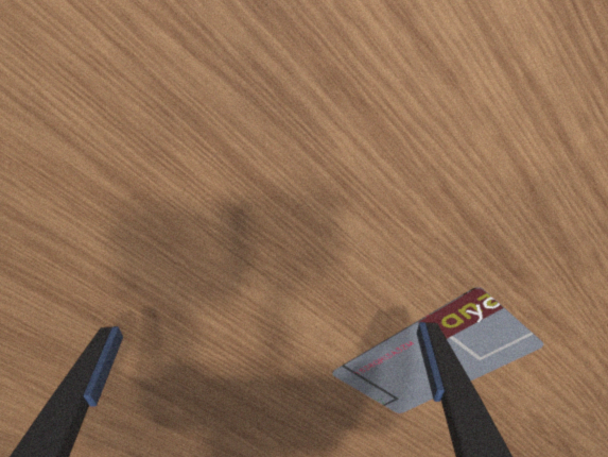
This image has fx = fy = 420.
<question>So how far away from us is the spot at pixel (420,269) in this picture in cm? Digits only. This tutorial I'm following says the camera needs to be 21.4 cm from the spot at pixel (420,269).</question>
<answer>16.6</answer>
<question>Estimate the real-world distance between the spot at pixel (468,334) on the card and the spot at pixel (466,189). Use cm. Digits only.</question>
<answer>7.7</answer>
